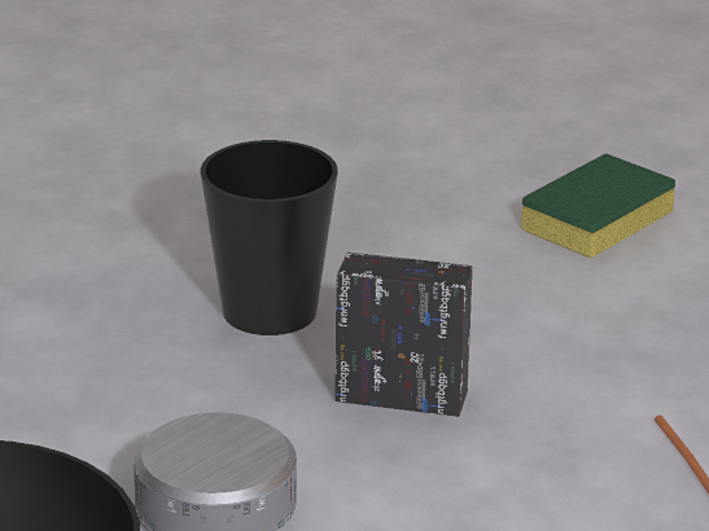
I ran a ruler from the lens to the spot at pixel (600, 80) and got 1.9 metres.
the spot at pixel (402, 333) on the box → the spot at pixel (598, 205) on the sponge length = 0.26 metres
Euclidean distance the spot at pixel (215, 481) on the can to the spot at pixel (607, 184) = 0.45 metres
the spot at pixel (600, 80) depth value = 1.9 metres
